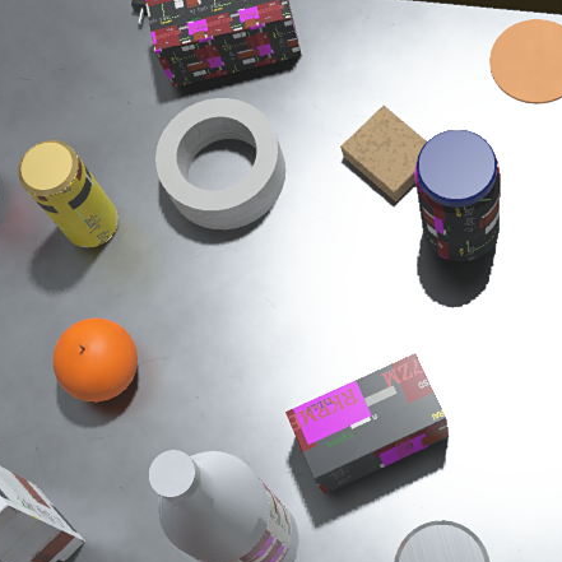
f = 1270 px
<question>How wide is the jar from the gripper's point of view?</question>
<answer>2.7 inches.</answer>
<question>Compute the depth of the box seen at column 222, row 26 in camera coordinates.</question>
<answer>47.3 inches.</answer>
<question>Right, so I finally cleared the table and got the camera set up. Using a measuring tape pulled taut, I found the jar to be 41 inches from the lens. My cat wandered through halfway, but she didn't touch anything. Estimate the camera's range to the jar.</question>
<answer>41 inches.</answer>
